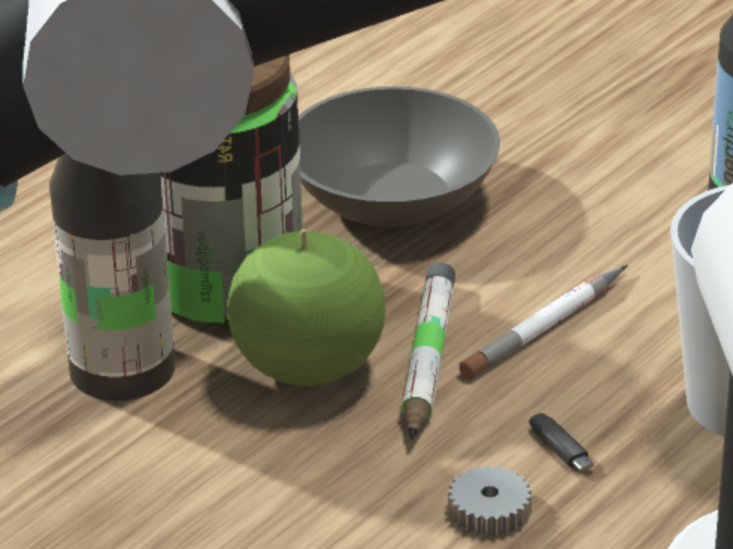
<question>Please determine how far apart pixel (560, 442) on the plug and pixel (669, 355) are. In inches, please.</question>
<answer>3.8 inches.</answer>
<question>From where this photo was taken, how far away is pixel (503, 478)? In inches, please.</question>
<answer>44.4 inches.</answer>
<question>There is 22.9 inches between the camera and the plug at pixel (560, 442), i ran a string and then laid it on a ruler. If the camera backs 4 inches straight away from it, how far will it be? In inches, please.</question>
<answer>26.9 inches.</answer>
